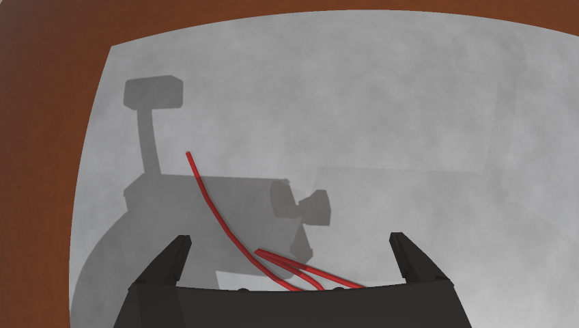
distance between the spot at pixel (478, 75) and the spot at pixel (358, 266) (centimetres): 20.5
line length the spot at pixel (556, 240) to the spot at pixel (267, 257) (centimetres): 25.7
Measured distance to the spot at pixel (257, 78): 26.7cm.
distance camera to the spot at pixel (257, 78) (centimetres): 26.7
